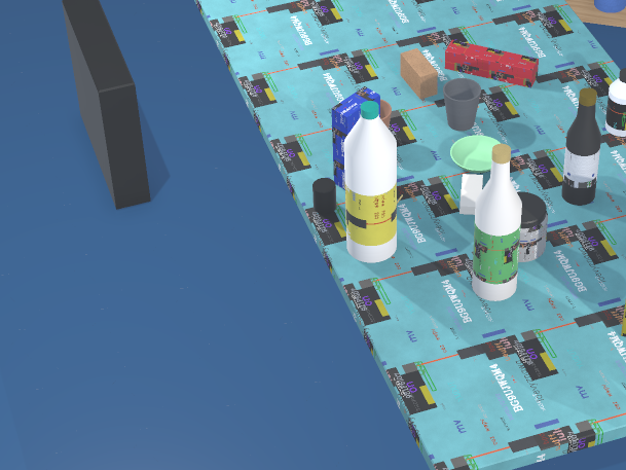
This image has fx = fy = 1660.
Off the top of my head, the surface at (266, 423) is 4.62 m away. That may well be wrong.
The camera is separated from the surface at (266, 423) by 3.69 m.
